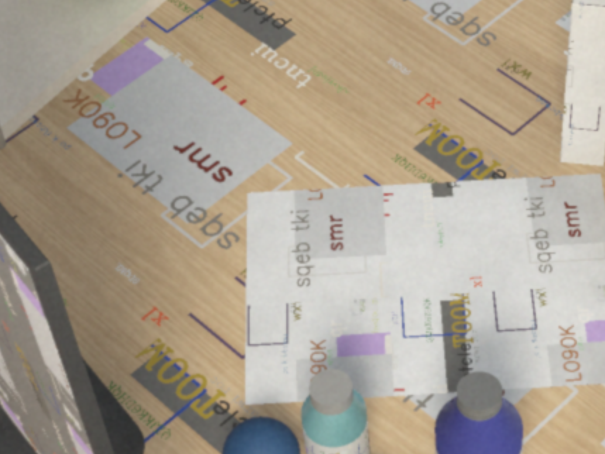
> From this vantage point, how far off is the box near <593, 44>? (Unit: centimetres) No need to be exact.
125 cm
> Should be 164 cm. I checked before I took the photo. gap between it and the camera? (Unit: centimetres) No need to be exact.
164 cm
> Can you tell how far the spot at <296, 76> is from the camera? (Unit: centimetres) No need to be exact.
190 cm
